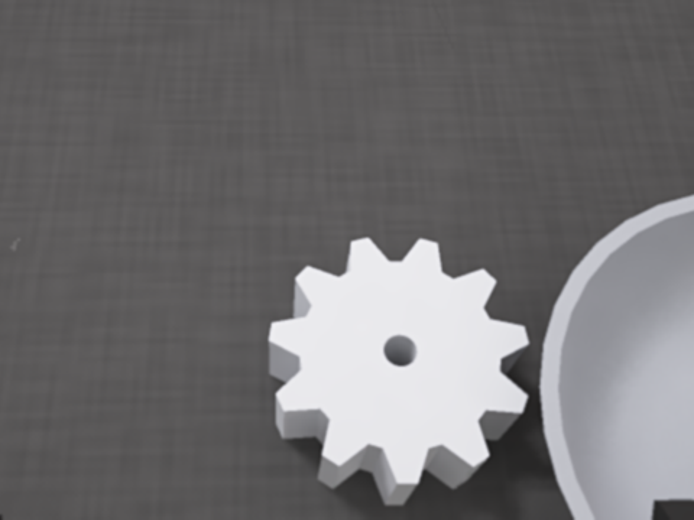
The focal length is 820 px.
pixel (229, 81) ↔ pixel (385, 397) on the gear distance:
9 centimetres
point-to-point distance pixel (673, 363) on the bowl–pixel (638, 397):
1 centimetre
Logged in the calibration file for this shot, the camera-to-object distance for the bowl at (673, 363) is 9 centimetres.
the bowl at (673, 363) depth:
9 centimetres
